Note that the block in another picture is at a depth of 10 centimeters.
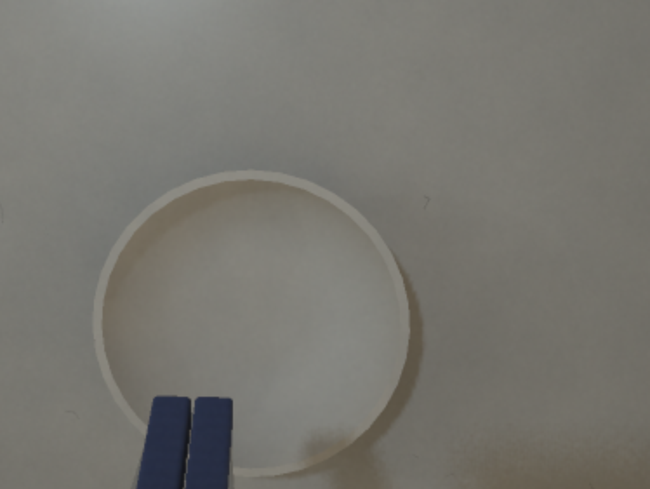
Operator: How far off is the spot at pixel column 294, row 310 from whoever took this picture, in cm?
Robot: About 24.5 centimeters
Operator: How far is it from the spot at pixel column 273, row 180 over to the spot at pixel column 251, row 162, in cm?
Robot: About 3.2 centimeters
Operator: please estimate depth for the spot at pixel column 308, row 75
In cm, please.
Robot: About 23.4 centimeters
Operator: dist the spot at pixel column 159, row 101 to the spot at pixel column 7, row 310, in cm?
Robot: About 9.7 centimeters
